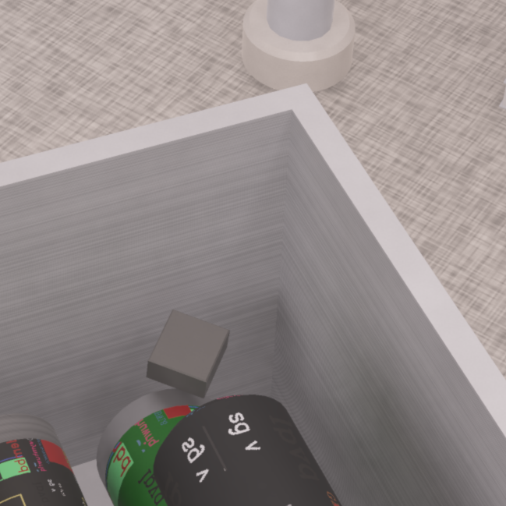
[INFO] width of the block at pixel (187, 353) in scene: 3.1 cm
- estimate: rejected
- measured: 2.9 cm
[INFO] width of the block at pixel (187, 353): 2.9 cm
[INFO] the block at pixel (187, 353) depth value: 73 cm
